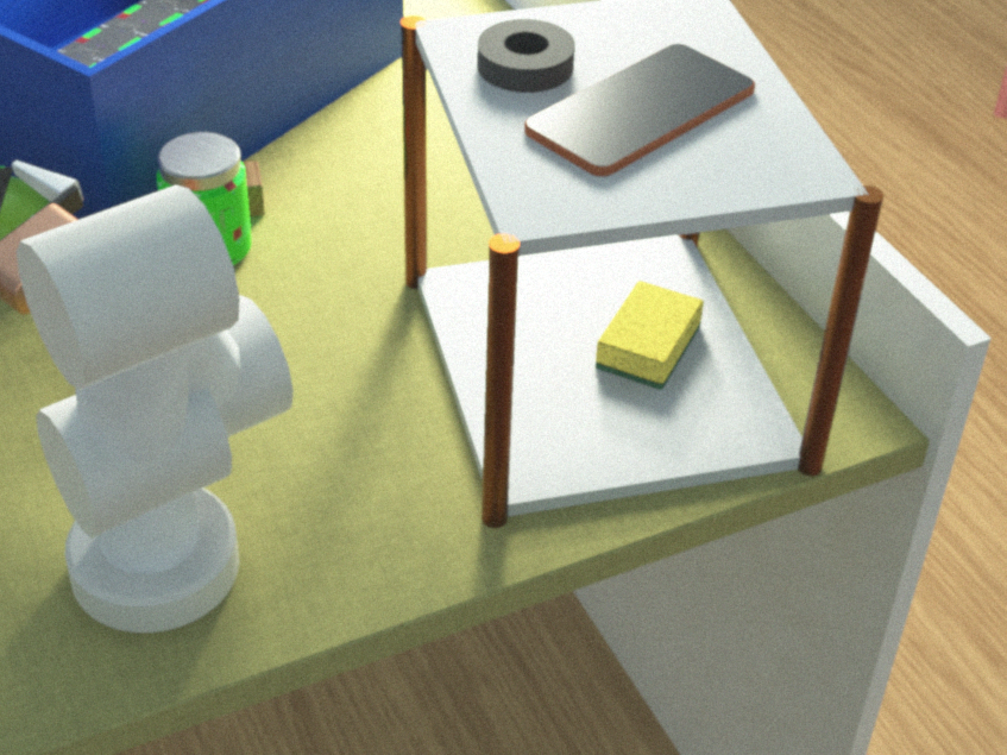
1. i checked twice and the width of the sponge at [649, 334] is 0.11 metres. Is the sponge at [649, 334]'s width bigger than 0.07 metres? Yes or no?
Yes
